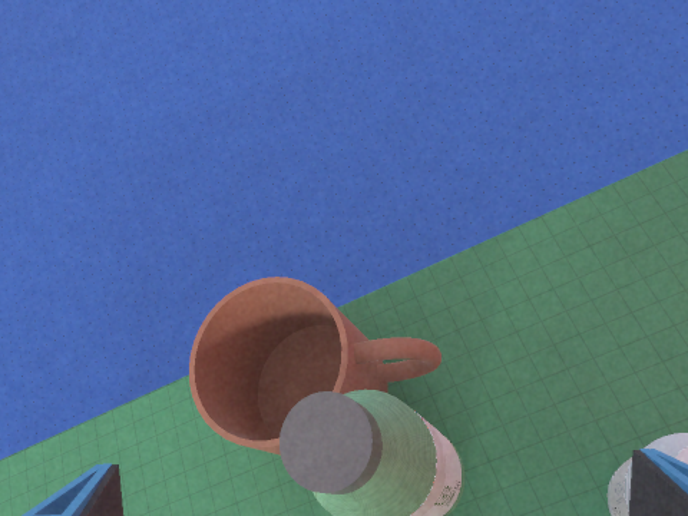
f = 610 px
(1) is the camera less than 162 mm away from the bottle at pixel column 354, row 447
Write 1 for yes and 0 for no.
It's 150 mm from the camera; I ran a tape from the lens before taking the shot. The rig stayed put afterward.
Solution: 1
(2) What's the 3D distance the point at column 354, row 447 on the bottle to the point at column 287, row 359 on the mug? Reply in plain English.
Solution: In the real scene, the point at column 354, row 447 on the bottle and the point at column 287, row 359 on the mug are separated by 152 mm, point to point.
